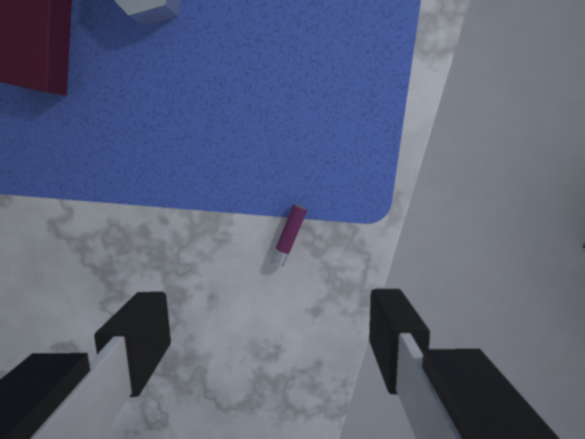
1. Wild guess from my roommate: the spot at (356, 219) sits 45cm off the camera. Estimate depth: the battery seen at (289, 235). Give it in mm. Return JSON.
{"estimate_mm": 239}
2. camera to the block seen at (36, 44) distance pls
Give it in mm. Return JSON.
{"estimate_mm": 208}
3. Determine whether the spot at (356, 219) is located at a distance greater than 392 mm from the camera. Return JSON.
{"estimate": false}
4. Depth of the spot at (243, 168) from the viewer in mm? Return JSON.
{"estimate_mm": 240}
